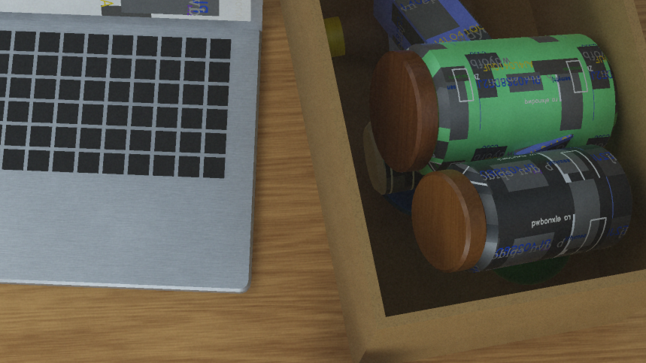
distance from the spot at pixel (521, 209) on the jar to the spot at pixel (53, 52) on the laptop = 16.4 inches
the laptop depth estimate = 43.3 inches
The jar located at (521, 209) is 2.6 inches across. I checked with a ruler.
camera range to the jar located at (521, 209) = 33.8 inches
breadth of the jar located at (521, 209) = 2.6 inches
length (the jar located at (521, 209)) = 5.5 inches
